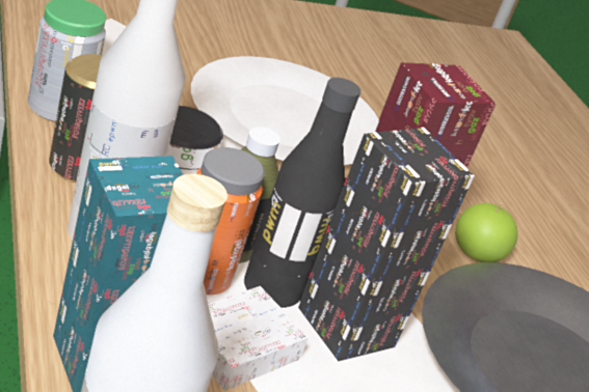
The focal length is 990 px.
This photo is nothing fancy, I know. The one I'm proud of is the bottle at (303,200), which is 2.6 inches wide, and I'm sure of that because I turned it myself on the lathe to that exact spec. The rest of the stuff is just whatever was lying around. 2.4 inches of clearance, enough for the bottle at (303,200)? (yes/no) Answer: no
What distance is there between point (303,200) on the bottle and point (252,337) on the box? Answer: around 5.7 inches
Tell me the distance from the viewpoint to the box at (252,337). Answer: around 38.5 inches
